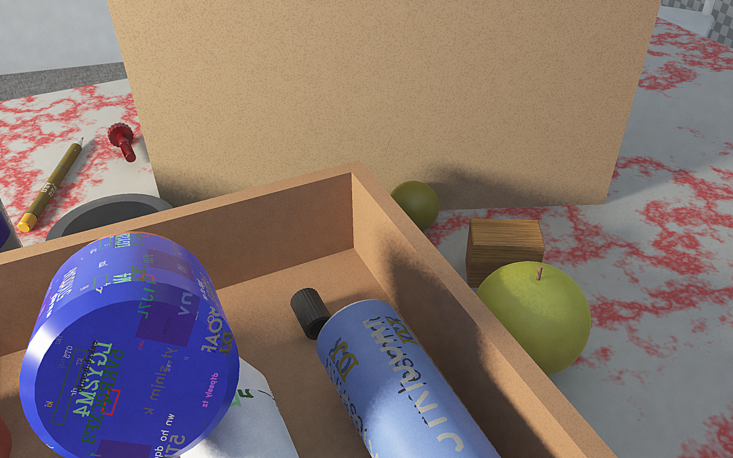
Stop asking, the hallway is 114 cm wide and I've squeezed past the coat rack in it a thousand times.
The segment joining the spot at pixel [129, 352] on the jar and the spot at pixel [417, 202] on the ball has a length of 27.9 cm.
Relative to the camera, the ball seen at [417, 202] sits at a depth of 48.2 cm.
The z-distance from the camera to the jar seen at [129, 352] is 24.9 cm.
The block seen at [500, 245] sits 43.2 cm from the camera.
